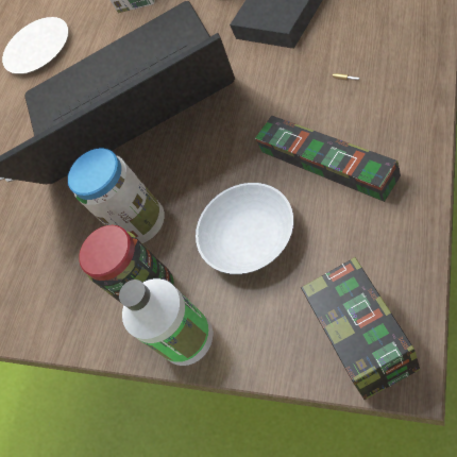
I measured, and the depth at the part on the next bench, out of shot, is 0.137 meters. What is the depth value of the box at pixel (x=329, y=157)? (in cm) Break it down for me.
Actual size: about 19.8 cm
Edge pixels: (261, 128), (396, 183)
Size in the image = sqrt((396 - 261)^2 + (183 - 128)^2) = 146 px
Focal length: about 600 px
Distance = focal length * actual size / size in the image = 600 * 19.8 / 146 = 81.4 cm
